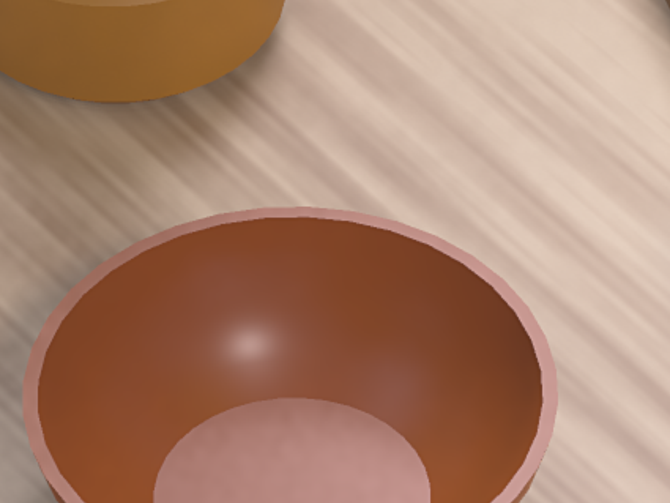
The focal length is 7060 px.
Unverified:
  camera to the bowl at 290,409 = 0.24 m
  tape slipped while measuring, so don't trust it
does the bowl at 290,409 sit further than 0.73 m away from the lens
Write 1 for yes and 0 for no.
1
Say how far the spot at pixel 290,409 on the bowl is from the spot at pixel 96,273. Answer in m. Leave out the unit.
0.05
